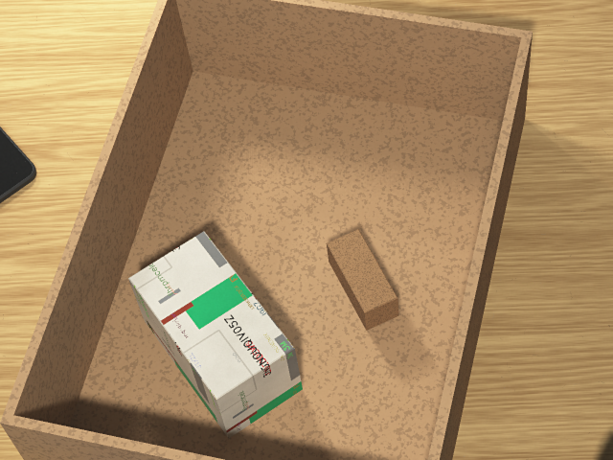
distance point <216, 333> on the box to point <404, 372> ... 155 mm
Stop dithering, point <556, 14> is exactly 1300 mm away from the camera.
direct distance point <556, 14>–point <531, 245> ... 233 mm
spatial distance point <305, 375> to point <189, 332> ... 108 mm
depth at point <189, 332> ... 1086 mm
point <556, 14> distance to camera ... 1300 mm
